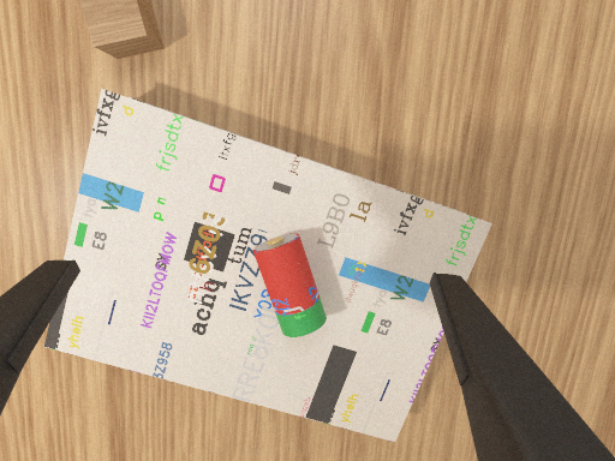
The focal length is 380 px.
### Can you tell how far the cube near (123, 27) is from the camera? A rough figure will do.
20 centimetres

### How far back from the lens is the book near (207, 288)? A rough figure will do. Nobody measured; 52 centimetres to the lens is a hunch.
22 centimetres

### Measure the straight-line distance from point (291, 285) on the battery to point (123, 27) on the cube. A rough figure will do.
16 centimetres

